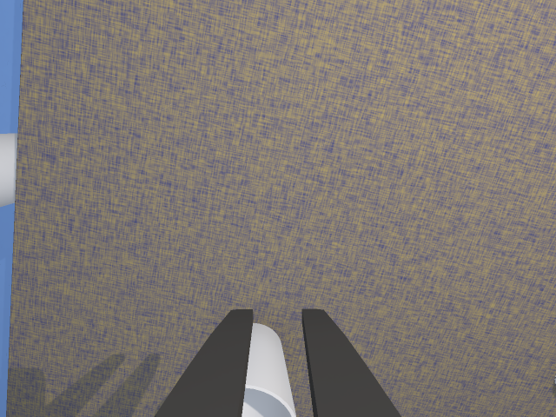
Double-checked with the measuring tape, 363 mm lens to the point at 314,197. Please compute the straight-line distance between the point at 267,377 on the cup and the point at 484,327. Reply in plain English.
Straight-line distance, the point at 267,377 on the cup to the point at 484,327: 272 mm.

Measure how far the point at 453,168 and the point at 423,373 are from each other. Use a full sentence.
The straight-line distance between the point at 453,168 and the point at 423,373 is 255 mm.

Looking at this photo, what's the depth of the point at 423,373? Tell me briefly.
The point at 423,373 sits 416 mm from the camera.

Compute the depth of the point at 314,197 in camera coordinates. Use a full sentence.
The point at 314,197 has a depth from the camera of 363 mm.

